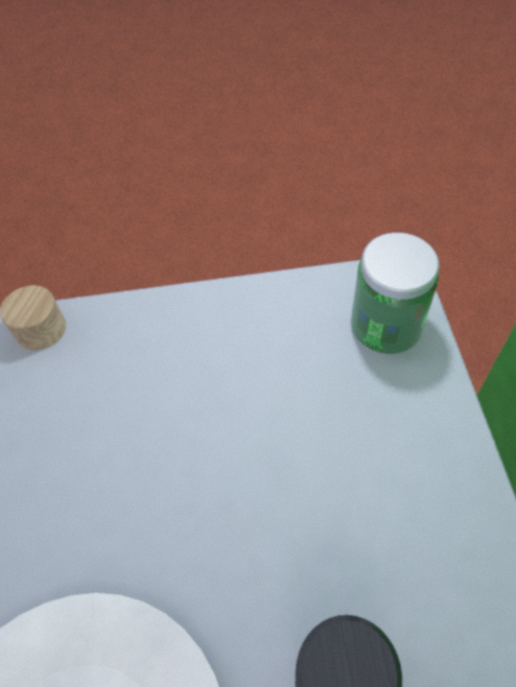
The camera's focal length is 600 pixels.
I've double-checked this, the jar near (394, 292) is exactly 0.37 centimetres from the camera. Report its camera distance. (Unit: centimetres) I think there's been a mix-up: it looks like 54.6 centimetres, not 0.37 centimetres.
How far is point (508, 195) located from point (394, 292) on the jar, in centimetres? Close to 130.3 centimetres.
